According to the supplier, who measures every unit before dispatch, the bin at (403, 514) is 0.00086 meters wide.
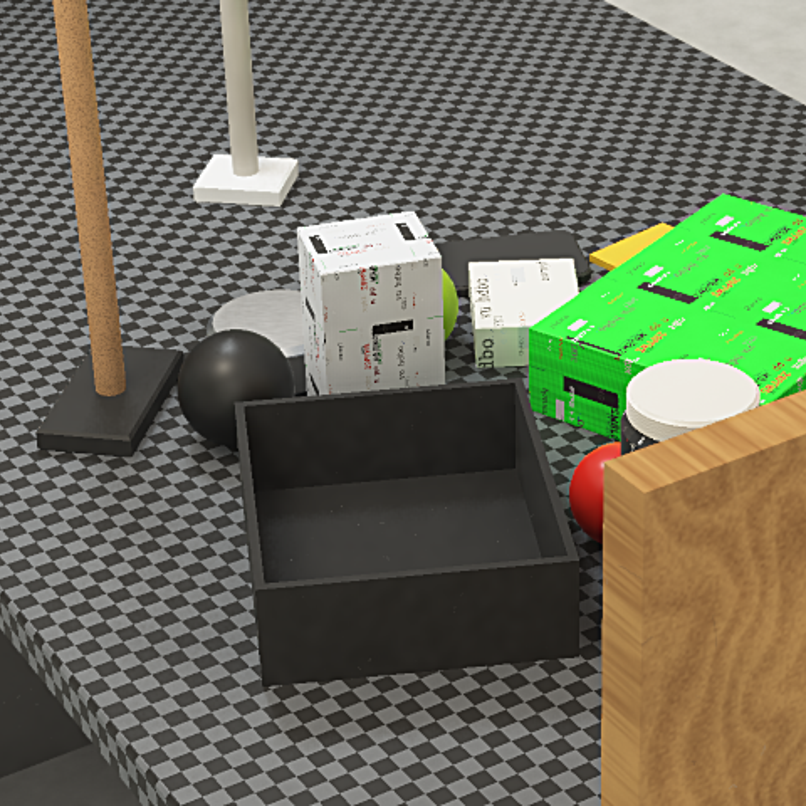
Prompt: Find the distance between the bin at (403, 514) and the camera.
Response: About 1.41 meters.

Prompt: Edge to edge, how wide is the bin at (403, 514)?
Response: About 0.16 meters, going by the photo. Is 0.00086 meters a typo?

